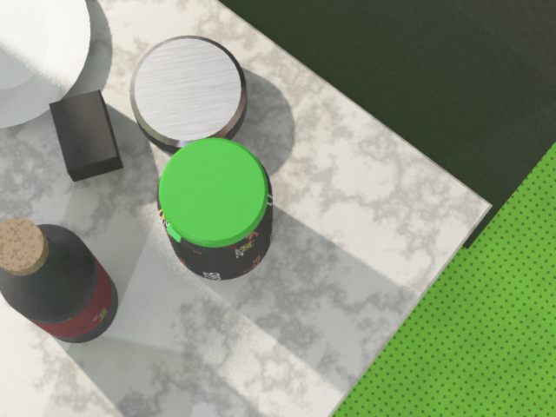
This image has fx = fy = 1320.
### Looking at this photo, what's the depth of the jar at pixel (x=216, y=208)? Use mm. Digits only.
832

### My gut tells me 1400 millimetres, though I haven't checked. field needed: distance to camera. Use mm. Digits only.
832

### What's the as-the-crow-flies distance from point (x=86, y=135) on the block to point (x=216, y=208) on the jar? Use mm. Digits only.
160

